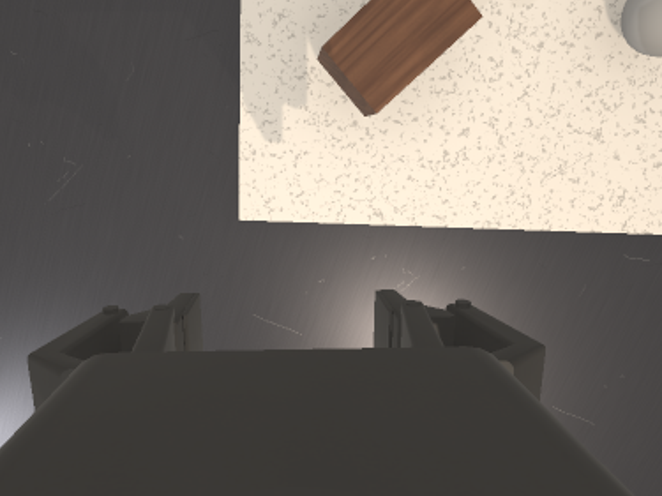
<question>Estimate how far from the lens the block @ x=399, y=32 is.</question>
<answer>21.4 cm</answer>
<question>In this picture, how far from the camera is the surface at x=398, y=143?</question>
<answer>26 cm</answer>
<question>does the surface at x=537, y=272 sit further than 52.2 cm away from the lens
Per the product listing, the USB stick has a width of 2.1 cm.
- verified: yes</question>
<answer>no</answer>
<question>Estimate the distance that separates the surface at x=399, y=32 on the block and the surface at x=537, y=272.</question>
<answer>15.9 cm</answer>
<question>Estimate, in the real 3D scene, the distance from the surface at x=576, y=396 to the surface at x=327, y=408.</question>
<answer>28.8 cm</answer>
